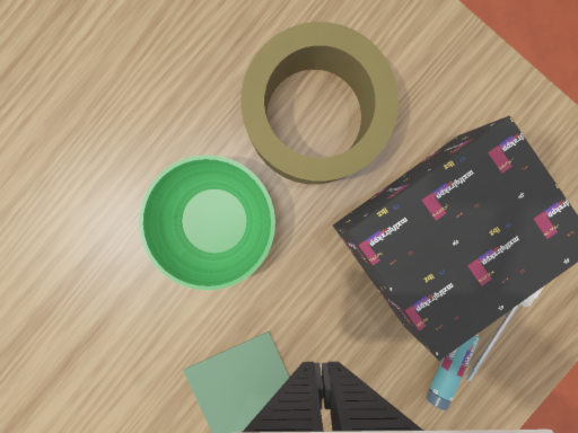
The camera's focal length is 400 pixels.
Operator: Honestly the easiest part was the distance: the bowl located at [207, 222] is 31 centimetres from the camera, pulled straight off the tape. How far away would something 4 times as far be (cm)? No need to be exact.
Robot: 124
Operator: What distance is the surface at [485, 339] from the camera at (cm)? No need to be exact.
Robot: 32
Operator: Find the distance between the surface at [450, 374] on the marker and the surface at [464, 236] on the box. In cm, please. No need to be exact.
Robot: 13
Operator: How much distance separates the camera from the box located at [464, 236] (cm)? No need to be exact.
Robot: 25
